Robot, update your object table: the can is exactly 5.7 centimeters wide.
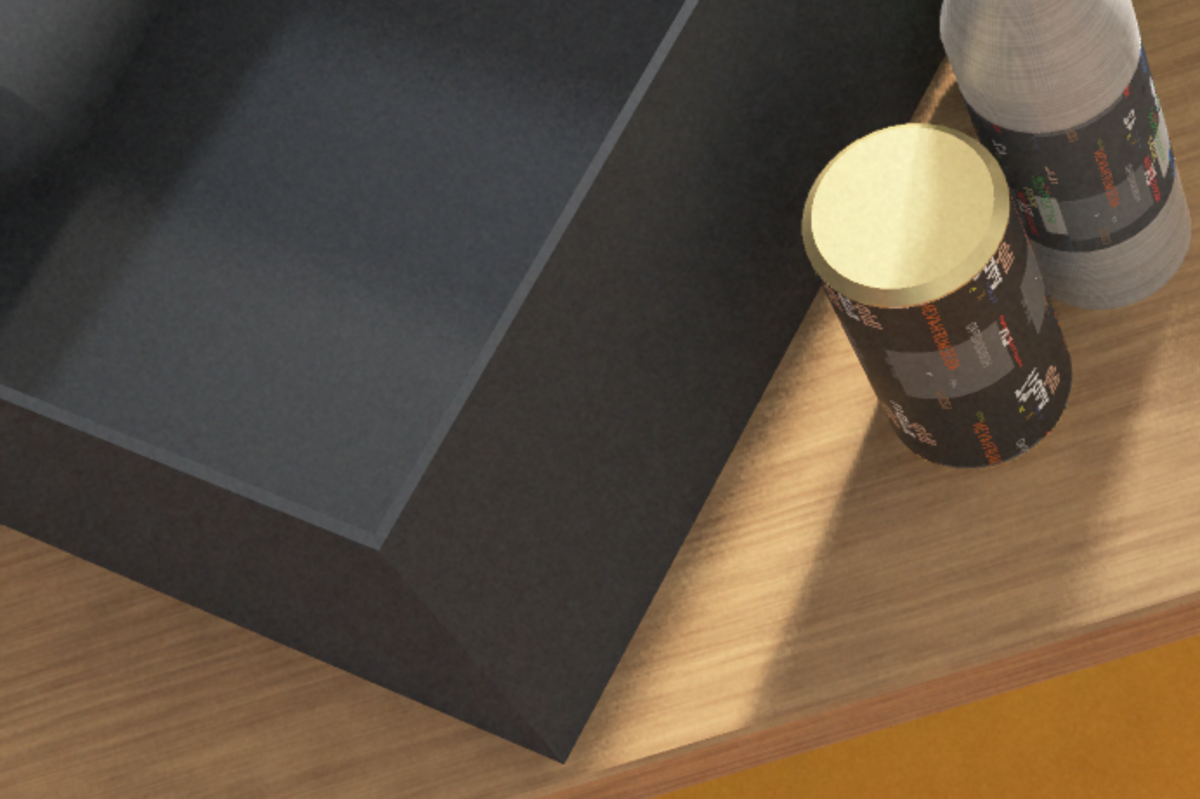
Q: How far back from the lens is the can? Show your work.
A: Physical span = 5.7 cm (from the question)
Edges: (849, 342), (1033, 252)
Apparent span = √((1033 − 849)² + (342 − 252)²) = 205 px
Focal length ≈ 3030 px
Distance = focal length × physical span / apparent span = 3030 × 5.7 / 205 = 84.2 cm
